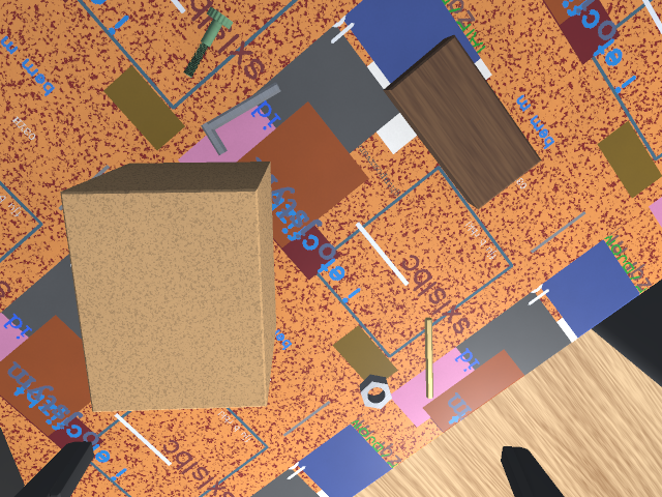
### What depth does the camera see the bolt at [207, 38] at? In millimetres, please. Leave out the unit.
251

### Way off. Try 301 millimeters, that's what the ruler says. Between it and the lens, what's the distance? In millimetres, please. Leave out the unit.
301

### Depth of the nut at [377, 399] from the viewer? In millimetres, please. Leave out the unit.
375

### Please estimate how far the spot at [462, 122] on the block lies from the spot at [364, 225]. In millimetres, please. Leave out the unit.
87

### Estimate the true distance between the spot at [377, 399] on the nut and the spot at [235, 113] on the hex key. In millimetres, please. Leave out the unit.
212

